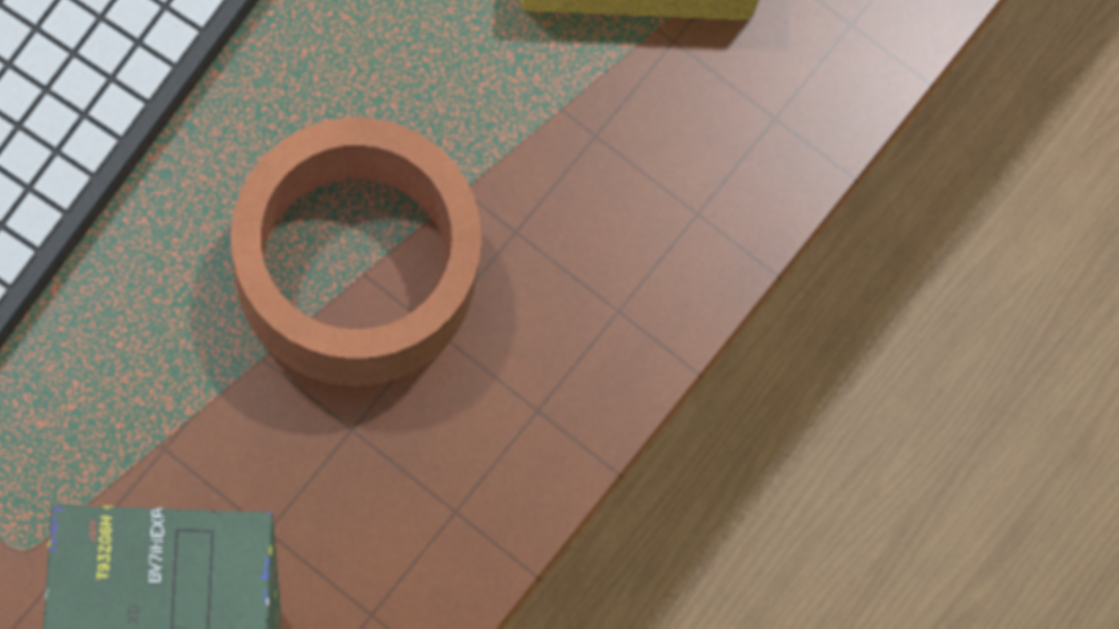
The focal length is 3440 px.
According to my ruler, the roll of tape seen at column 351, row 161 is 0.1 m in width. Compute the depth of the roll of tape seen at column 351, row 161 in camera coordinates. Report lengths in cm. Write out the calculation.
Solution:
True size ≈ 10.0 cm, as given
Endpoints: (232, 251), (479, 251)
Size in the image = 479 − 232 = 247 px
Distance from the camera = focal length × true size ÷ size in the image = 3440 × 10.0 ÷ 247 = 139.3 cm
